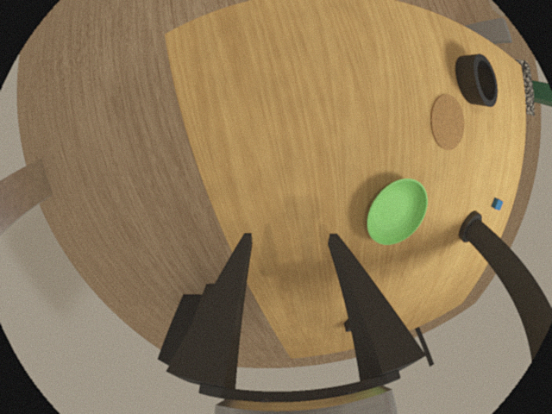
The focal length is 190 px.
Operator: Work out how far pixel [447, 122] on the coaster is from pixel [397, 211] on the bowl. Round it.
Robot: 8 inches.
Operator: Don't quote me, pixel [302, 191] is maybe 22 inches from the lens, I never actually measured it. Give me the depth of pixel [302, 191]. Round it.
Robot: 11 inches.
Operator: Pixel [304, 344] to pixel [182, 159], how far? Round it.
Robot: 48 inches.
